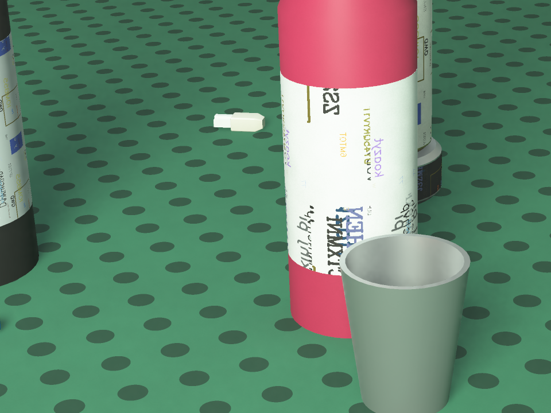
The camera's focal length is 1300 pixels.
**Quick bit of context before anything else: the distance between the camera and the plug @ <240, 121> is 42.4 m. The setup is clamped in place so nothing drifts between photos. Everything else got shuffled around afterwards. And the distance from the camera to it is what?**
Roughly 42.4 inches. The 42.4 m figure must have the wrong number or unit.

